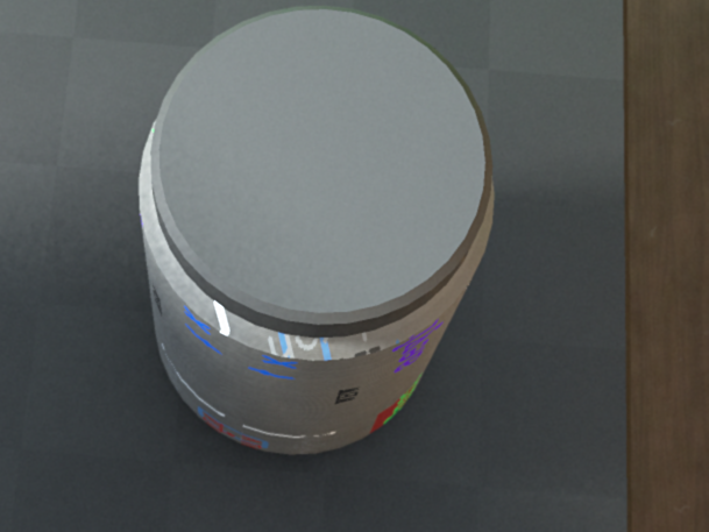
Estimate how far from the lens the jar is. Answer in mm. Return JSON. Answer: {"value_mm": 344}
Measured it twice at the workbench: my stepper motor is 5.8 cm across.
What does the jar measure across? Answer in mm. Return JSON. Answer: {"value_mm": 79}
